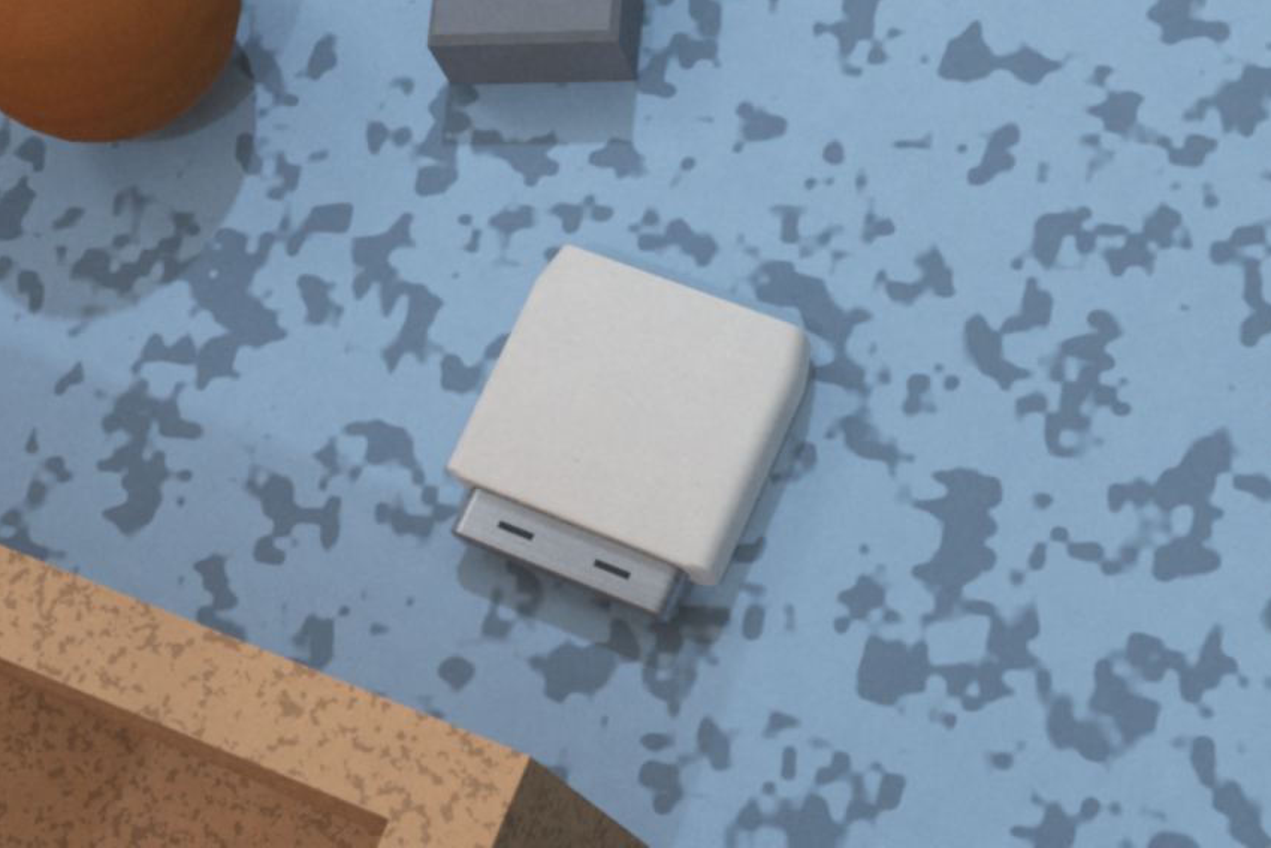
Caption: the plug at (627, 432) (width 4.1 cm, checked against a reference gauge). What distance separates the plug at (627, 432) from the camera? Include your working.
True size = 4.1 cm, as given
Endpoints: (492, 372), (758, 491)
Apparent size = √((758 - 492)² + (491 - 372)²) = 291 px
Focal length ≈ 2360 px
Depth = focal length × true size / apparent size = 2360 × 4.1 / 291 = 33.3 cm
